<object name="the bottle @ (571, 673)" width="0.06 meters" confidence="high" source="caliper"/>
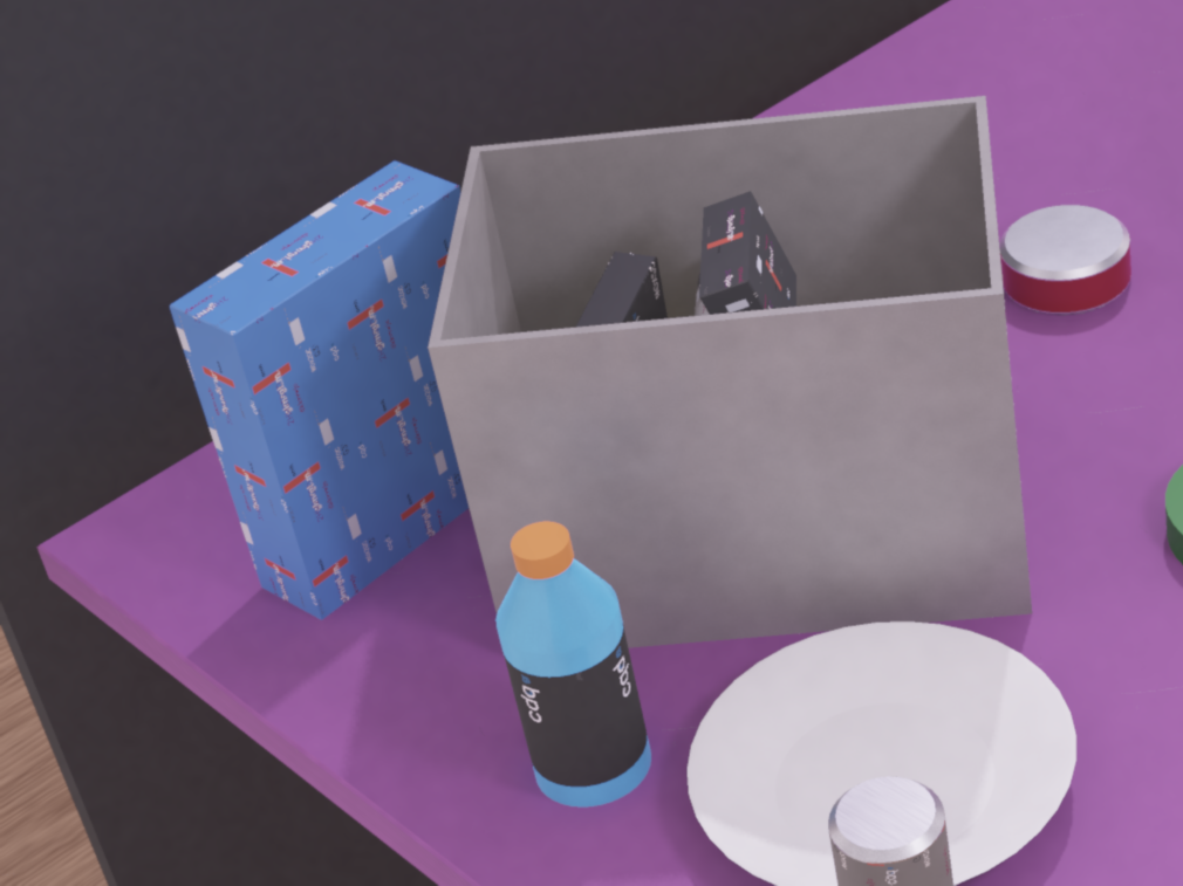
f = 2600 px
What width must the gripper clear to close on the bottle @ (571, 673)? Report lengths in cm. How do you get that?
Actual span = 6.0 cm (as stated)
So the width is 6.0 cm.
